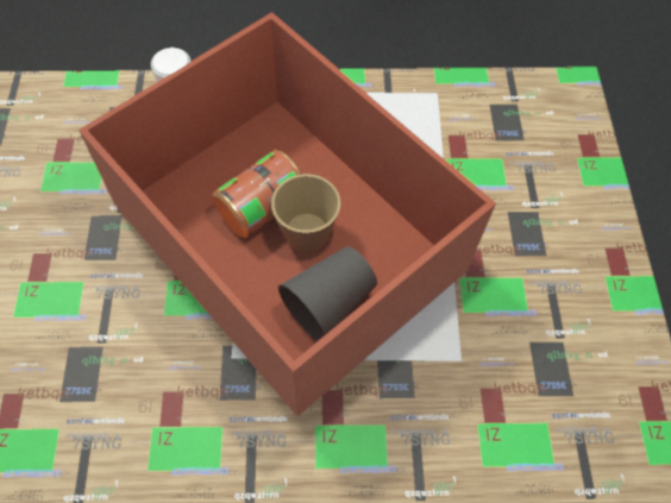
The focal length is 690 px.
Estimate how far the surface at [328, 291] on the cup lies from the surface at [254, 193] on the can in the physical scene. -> approximately 17.6 centimeters
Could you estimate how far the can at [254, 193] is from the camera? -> approximately 89.7 centimeters
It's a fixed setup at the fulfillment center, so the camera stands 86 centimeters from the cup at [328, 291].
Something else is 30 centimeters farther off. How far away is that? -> 116 centimeters
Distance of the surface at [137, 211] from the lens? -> approximately 88.4 centimeters
